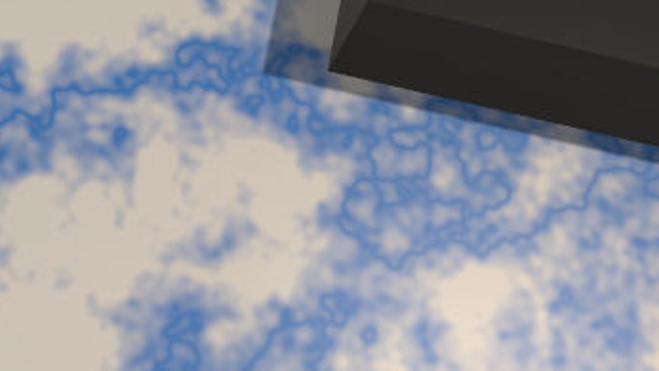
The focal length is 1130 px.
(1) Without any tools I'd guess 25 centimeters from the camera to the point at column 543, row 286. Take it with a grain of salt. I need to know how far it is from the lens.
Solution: 20 centimeters.
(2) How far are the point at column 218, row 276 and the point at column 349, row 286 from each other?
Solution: 2 centimeters.
